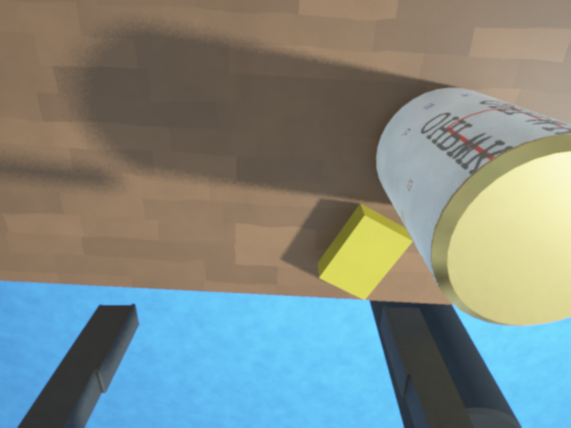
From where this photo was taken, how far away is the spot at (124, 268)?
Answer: Around 26.8 cm
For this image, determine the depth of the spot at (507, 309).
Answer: Around 14 cm
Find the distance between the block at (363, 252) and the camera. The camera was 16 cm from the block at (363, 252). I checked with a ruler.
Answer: 16 cm
